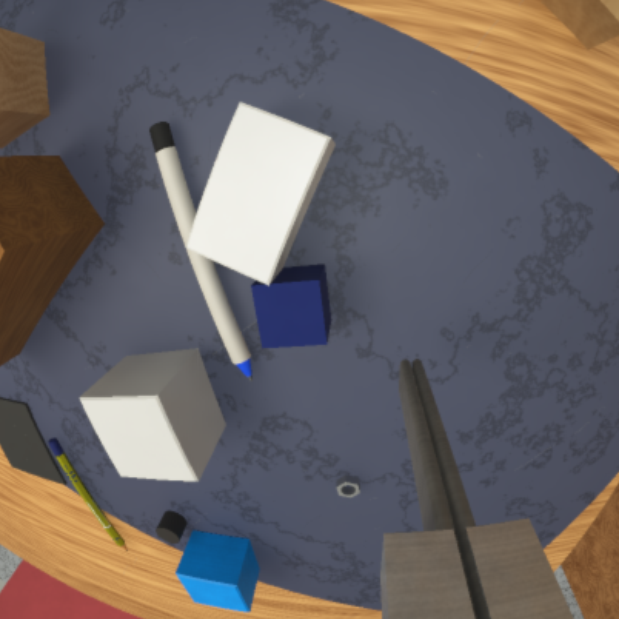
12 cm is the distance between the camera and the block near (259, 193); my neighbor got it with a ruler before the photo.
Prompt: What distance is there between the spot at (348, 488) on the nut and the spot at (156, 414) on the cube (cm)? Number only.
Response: 11.4

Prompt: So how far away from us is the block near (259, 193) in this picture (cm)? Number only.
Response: 12

